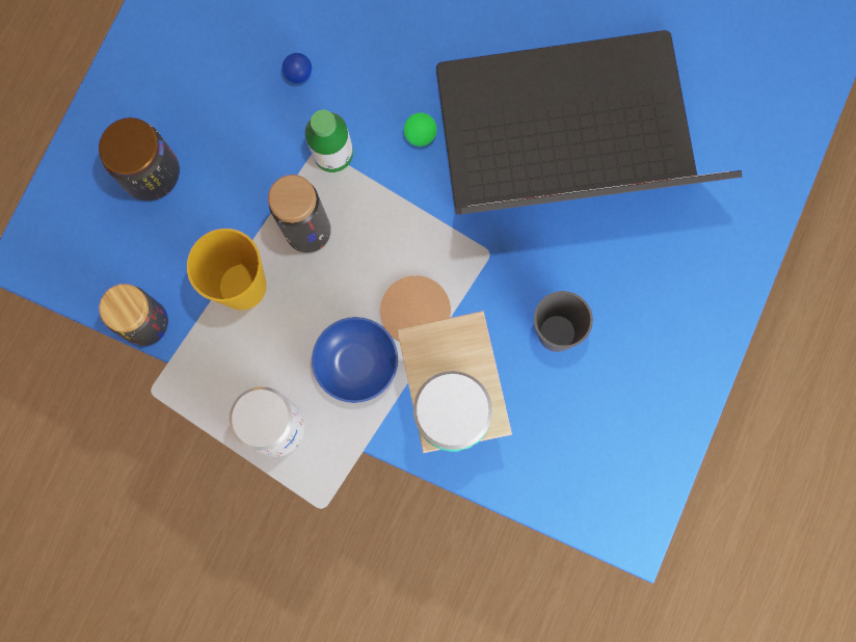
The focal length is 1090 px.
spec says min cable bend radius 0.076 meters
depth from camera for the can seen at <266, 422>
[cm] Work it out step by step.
True span ≈ 7.2 cm
Opposite edges: (253, 450), (281, 393)
Span in pixels = √((281 - 253)² + (450 - 393)²) = 64 px
Depth = focal length · true span / span in pixels = 1090 · 7.2 / 64 = 122.6 cm
